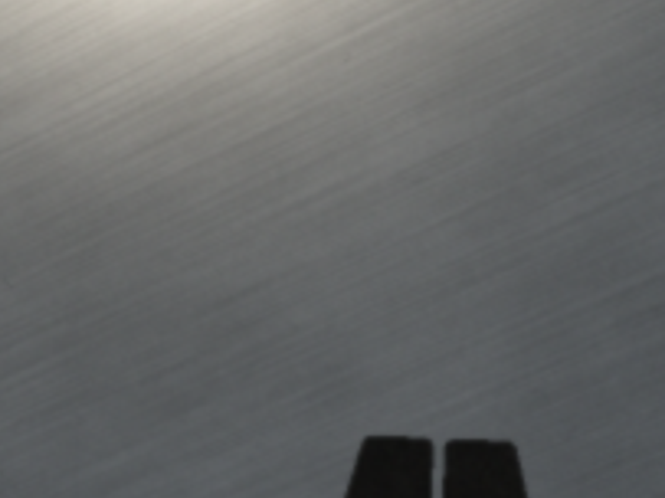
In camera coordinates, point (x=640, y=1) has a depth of 35cm.
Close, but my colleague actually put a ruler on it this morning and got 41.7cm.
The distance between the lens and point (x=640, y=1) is 41.7cm.
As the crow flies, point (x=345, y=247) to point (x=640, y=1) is 11.8cm.
